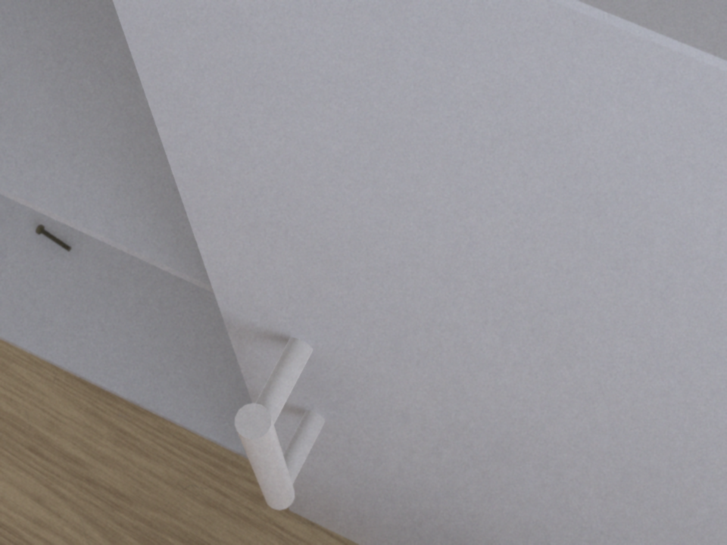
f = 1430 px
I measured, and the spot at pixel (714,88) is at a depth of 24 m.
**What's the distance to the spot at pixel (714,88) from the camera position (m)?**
Roughly 0.208 m. The 24 m figure must have the wrong number or unit.

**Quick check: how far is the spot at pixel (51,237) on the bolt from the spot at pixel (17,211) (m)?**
0.028 m

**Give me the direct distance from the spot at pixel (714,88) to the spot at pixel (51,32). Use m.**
Approximately 0.362 m.

